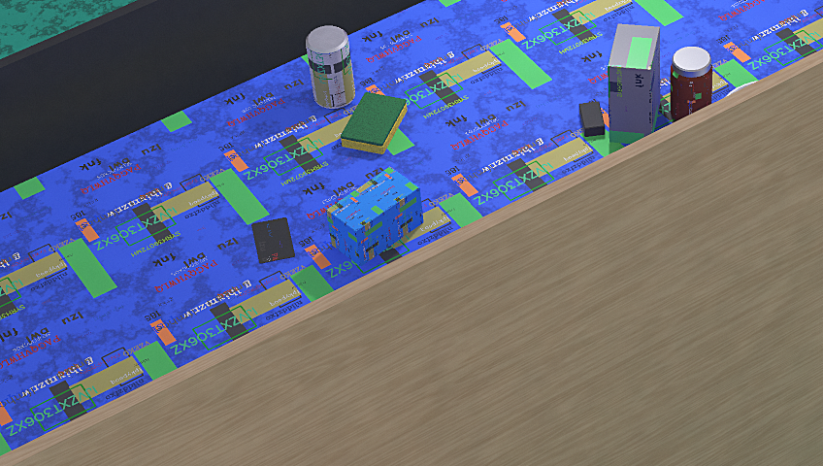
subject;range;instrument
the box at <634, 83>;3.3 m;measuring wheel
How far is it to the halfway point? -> That would be 1.65 m.
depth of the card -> 3.3 m from the camera.
